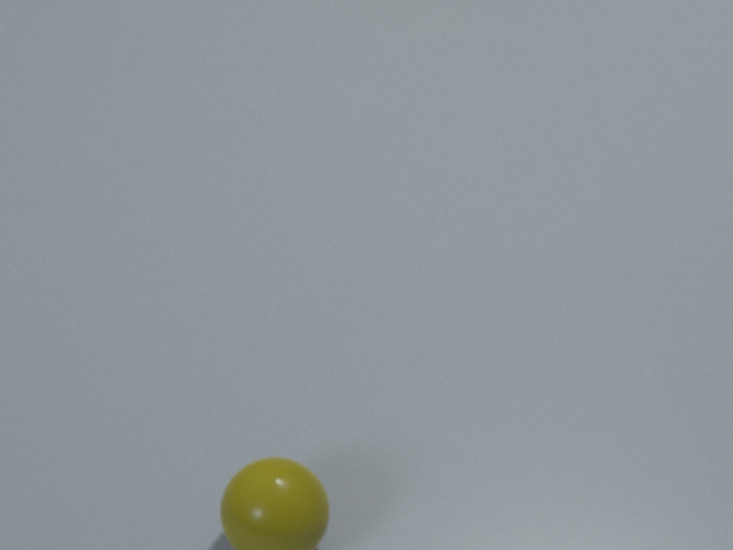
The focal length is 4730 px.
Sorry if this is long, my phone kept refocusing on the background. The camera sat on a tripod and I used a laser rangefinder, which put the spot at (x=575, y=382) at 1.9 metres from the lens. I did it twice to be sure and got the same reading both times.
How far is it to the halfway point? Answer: 0.95 metres
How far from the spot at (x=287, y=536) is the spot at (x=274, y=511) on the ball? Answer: 0.01 metres
